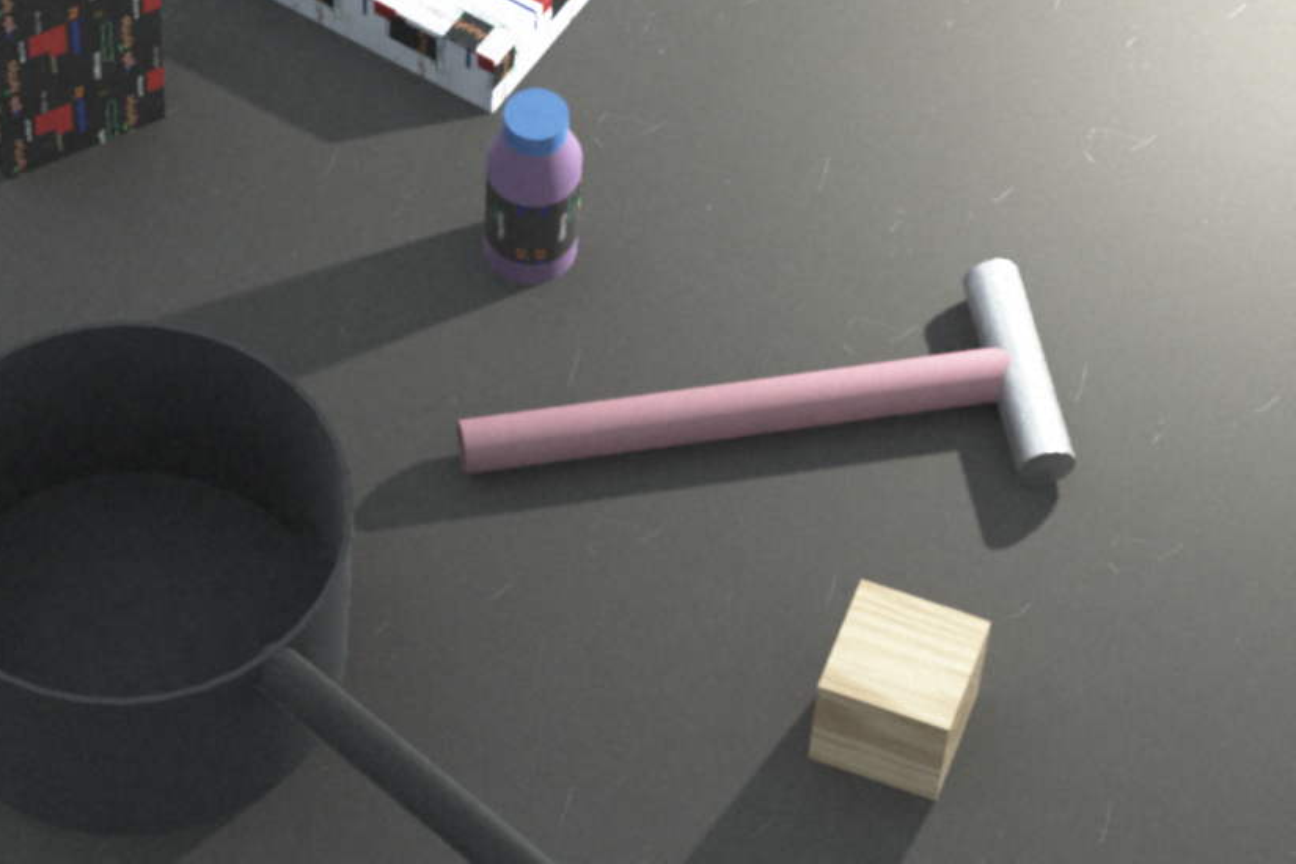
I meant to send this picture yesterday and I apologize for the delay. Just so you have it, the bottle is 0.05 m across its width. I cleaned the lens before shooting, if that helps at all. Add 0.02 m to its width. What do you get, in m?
It works out to 0.07 m.
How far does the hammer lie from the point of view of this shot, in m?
2.73 m from the camera.
